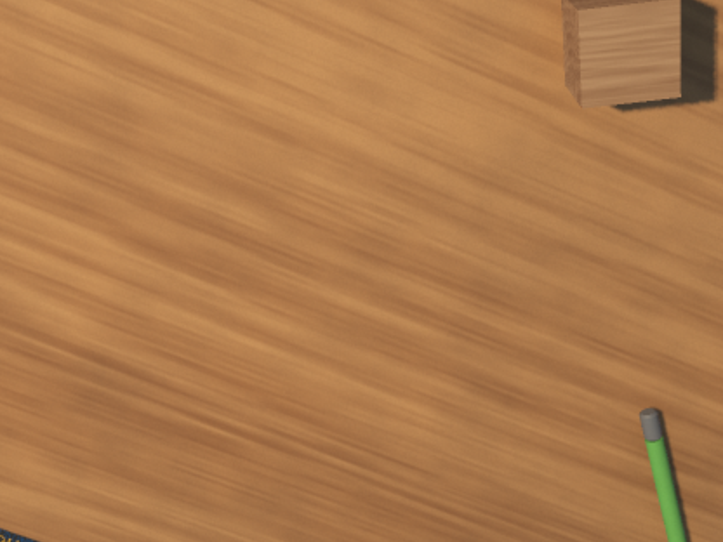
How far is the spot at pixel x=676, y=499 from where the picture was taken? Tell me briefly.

It's about 46.4 cm away.

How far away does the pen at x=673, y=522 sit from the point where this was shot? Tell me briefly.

46.5 cm from the camera.

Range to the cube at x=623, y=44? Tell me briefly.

The cube at x=623, y=44 sits about 36.8 cm away.

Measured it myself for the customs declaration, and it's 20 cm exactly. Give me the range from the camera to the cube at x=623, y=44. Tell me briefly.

According to the information above, 20 cm.

